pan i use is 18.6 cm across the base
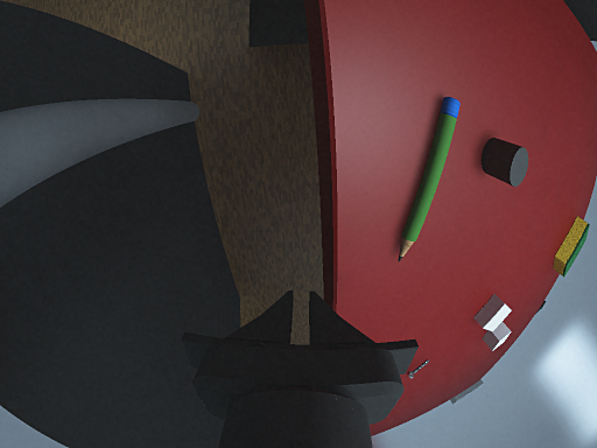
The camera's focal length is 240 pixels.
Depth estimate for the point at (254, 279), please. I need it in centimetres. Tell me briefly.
127 centimeters, roughly.
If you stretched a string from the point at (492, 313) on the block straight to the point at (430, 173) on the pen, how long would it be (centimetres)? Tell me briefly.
Estimated: 25 centimeters.
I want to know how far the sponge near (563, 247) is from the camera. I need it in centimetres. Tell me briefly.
Somewhere near 25.4 centimeters.
